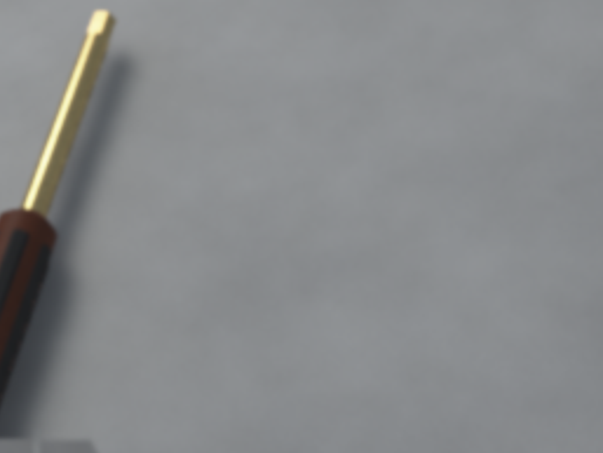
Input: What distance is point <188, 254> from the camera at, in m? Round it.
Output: 0.31 metres
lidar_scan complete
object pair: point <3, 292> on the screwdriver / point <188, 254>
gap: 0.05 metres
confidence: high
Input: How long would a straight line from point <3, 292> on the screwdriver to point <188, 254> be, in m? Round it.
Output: 0.05 metres
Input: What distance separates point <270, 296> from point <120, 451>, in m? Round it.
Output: 0.05 metres
